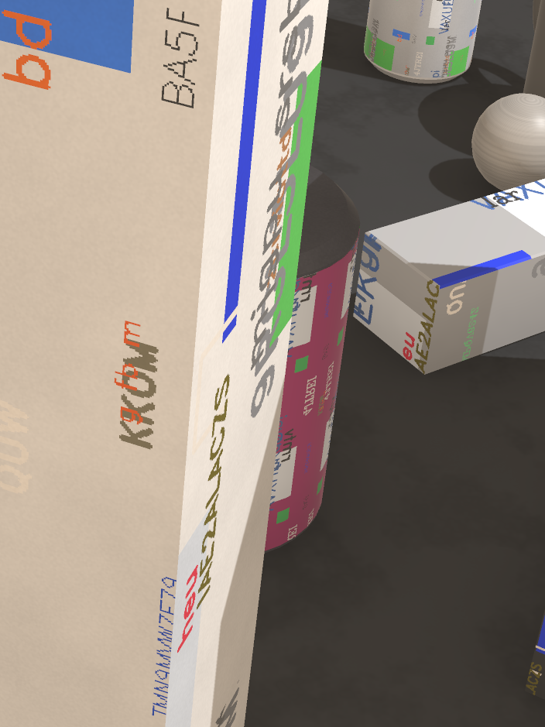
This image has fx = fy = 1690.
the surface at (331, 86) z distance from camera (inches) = 31.7
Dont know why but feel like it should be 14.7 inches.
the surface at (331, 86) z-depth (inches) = 31.7
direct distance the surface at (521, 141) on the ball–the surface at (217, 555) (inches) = 15.7
